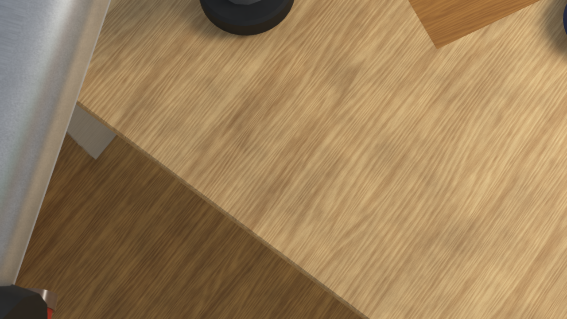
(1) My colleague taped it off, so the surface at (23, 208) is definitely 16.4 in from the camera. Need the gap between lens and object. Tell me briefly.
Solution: From what you told me, 16.4 in.
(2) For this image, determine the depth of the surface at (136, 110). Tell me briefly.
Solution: Depth: 36.1 in.
